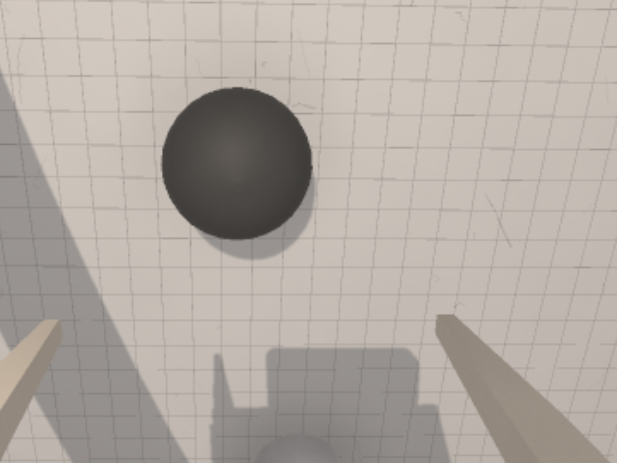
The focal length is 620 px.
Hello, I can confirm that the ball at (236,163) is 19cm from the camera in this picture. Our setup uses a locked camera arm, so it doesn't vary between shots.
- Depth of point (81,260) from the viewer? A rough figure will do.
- 25cm
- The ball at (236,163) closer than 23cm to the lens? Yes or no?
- Yes
